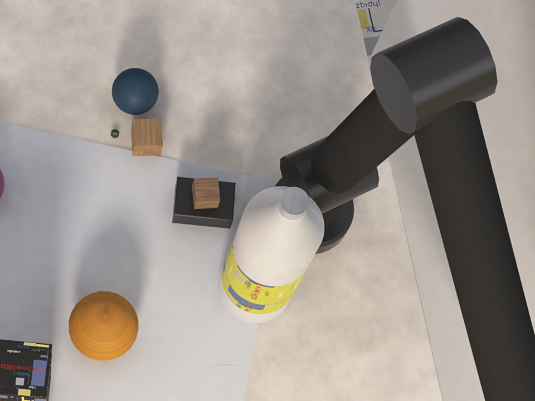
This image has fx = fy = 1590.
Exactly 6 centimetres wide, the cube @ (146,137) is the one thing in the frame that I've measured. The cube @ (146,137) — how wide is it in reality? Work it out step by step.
Real span: about 6.0 cm (as stated)
Answer: 6.0 cm
